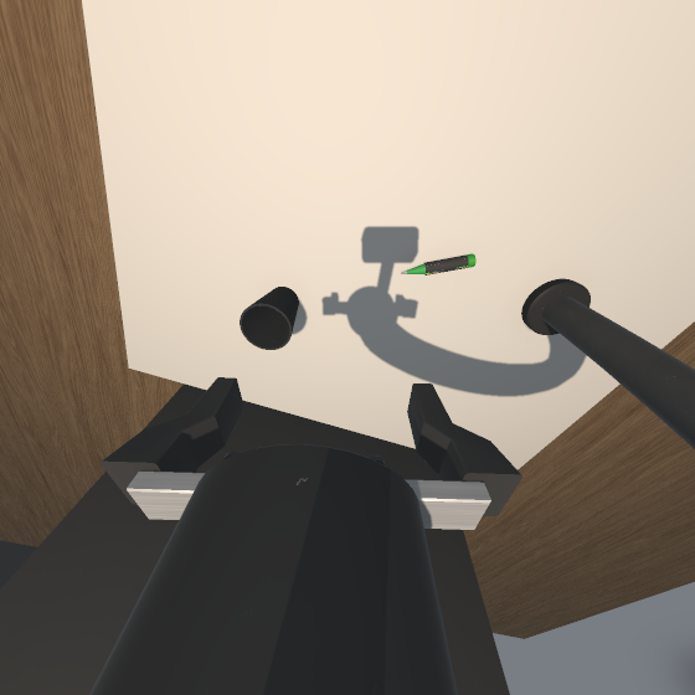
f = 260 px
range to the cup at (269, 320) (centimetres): 43
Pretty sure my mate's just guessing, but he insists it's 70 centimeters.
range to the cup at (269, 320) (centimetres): 43
